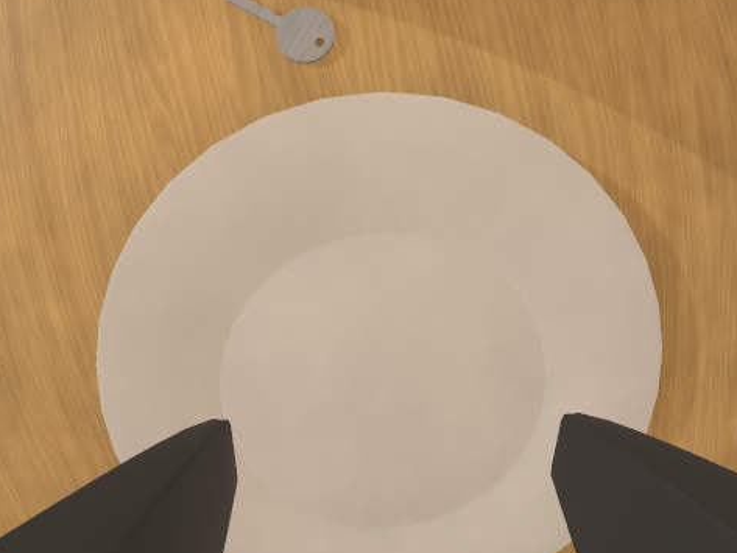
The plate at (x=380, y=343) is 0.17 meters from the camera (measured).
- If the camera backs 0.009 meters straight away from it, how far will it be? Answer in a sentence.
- Going by the figure you gave, it's 0.179 meters.
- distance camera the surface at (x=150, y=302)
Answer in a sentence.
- The depth is 0.157 meters.
